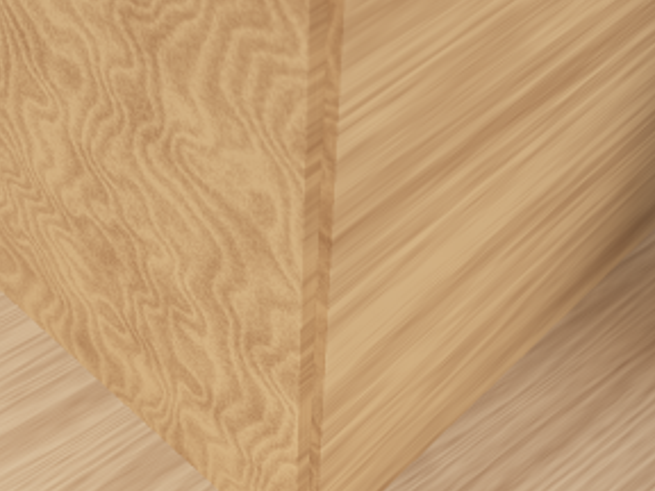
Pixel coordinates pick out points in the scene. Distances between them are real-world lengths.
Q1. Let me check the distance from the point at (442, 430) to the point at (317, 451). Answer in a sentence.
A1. A string stretched from the point at (442, 430) to the point at (317, 451) would measure 7.6 cm.

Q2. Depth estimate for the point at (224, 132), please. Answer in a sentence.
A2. The point at (224, 132) is at a depth of 23.6 cm.

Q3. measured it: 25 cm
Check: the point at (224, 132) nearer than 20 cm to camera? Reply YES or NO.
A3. NO.

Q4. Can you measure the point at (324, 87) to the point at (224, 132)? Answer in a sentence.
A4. Between the point at (324, 87) and the point at (224, 132), the distance is 3.4 cm.

